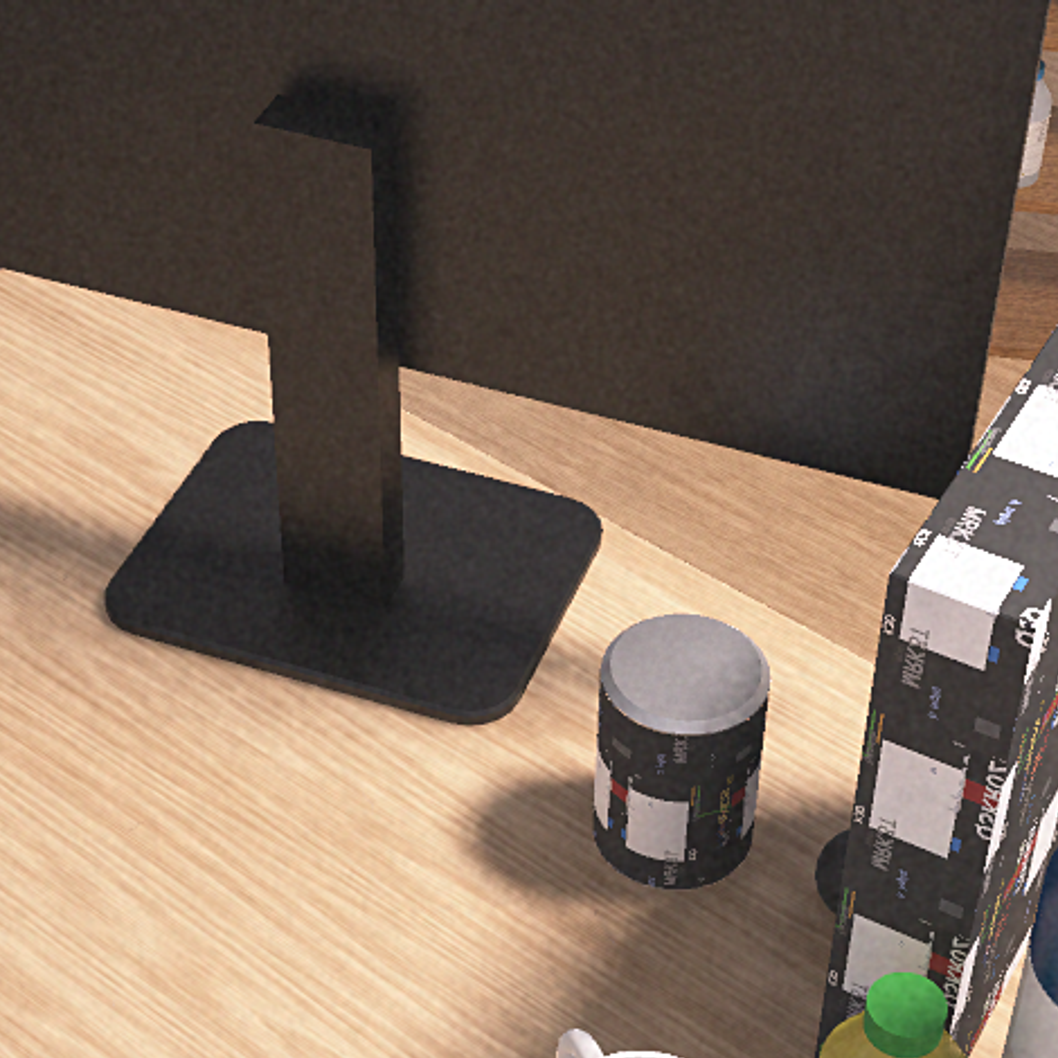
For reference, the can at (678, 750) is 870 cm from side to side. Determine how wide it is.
870 cm can't be right. It looks like about 7.1 cm.
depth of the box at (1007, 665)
85.5 cm.
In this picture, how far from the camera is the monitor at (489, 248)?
110.8 cm.
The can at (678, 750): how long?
12.5 cm.
